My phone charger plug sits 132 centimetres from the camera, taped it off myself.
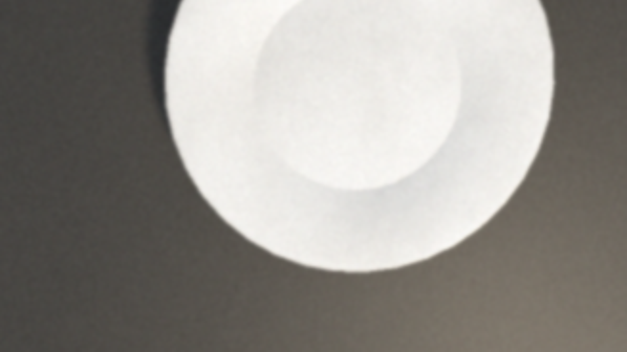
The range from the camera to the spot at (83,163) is 28 centimetres.
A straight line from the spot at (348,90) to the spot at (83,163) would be 13 centimetres long.
